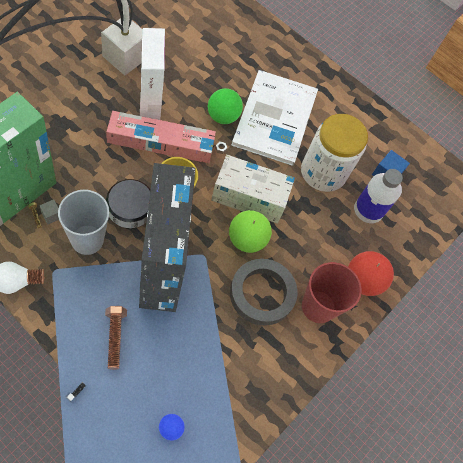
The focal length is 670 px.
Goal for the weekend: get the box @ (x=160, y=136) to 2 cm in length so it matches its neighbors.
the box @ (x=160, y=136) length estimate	20 cm
